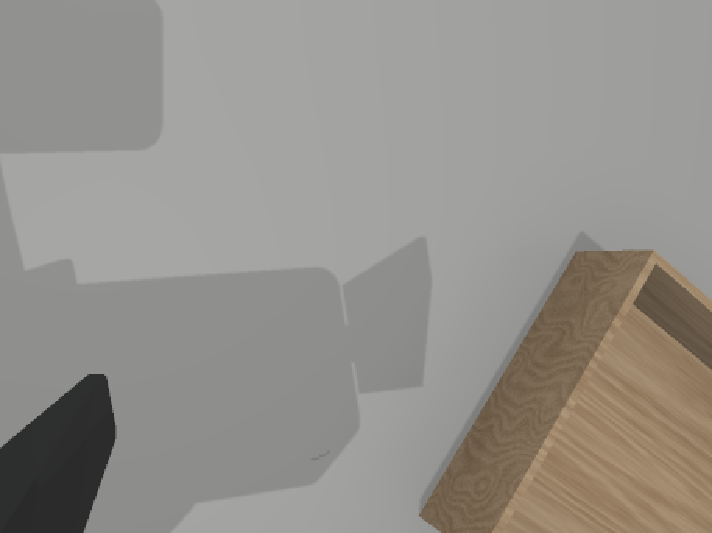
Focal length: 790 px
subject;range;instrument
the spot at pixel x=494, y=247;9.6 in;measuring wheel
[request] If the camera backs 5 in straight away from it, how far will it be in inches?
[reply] 14.6 in
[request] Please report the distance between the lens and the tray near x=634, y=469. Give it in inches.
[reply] 10.2 in
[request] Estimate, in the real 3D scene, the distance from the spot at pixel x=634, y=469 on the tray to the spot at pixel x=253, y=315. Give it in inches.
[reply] 5.4 in
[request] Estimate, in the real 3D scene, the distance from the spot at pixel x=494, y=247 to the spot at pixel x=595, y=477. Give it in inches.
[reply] 3.2 in
